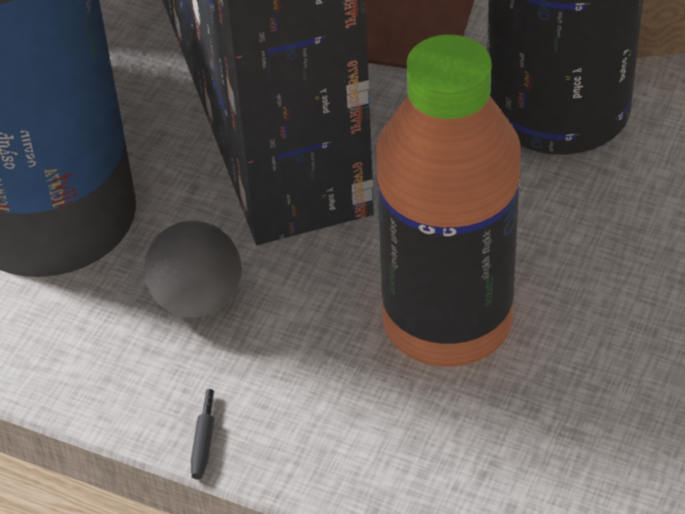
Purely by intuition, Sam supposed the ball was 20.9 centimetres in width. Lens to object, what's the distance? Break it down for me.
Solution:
Actual span ≈ 3.9 cm
Opposite edges: (144, 268), (241, 268)
Span in the image = 241 − 144 = 97 px
Focal length ≈ 1810 px
Distance = focal length × actual span ÷ span in the image = 1810 × 3.9 ÷ 97 = 72.8 cm
